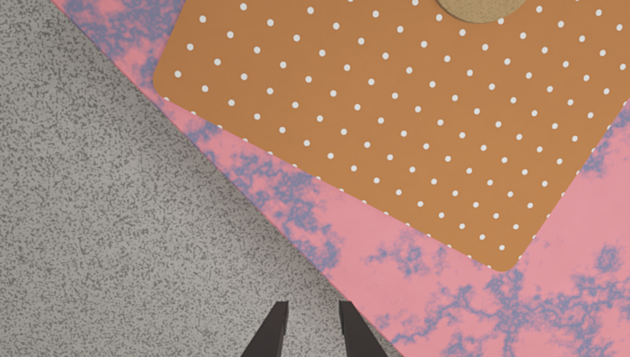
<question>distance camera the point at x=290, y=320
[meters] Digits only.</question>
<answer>1.168</answer>
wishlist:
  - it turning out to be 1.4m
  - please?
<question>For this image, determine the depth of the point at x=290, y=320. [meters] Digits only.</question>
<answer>1.168</answer>
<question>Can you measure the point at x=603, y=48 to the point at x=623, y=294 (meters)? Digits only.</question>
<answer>0.241</answer>
